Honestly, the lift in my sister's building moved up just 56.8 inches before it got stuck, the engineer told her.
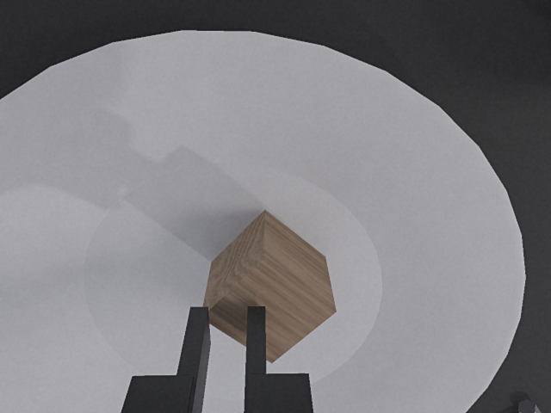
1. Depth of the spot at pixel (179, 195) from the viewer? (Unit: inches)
About 6.3 inches
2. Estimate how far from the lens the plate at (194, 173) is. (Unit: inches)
About 6.1 inches
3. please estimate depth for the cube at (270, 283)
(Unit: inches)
About 5.5 inches
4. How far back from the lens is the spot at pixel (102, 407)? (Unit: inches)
About 7.8 inches
